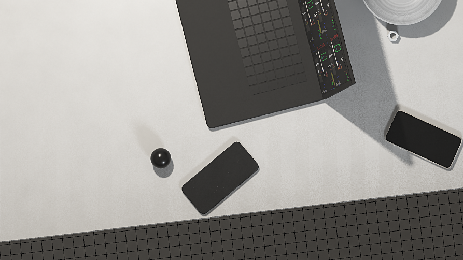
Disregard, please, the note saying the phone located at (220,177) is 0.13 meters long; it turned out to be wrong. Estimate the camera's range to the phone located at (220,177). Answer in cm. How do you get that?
Real span ~ 14.5 cm
Opposite edges: (191, 201), (249, 153)
Span in pixels = sqrt((249 - 191)**2 + (201 - 153)**2) = 75 px
Focal length ~ 1590 px
Depth = focal length * real span / span in pixels = 1590 * 14.5 / 75 = 307.4 cm
